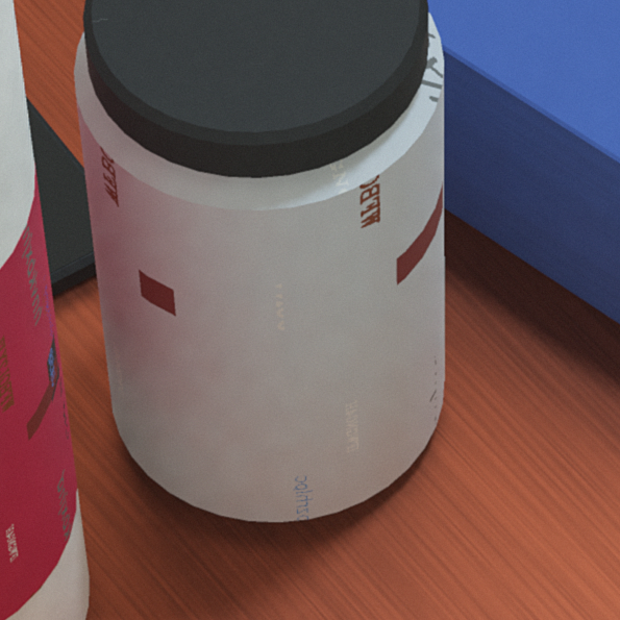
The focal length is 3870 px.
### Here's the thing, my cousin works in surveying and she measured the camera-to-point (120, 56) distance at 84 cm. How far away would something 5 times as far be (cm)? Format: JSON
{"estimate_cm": 420}

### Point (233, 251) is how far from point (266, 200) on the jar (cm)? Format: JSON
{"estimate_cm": 1.8}

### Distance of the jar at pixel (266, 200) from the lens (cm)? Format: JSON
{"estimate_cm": 83.8}

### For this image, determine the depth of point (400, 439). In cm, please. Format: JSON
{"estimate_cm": 92.9}

